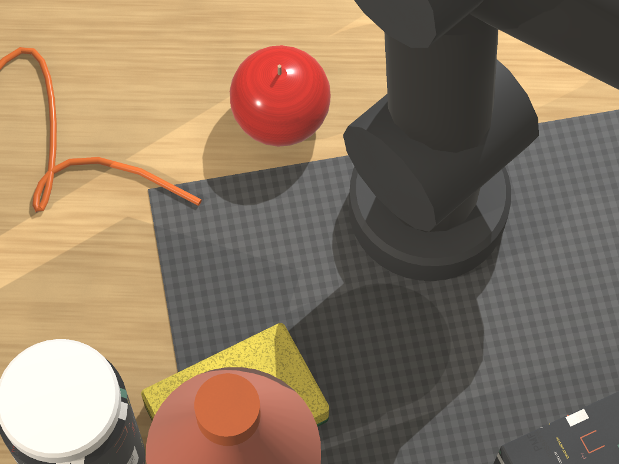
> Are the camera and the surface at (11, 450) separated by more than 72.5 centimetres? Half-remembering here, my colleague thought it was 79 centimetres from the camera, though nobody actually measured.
yes
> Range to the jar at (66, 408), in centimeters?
90.2 centimetres
